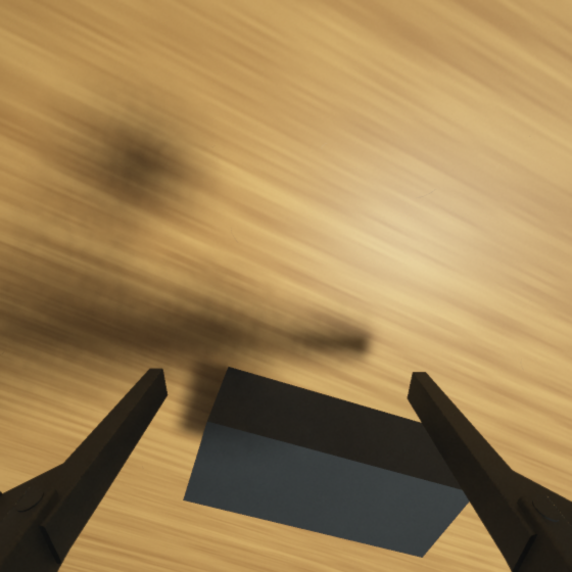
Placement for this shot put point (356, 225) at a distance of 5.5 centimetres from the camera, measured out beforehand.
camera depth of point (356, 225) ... 5.5 centimetres.
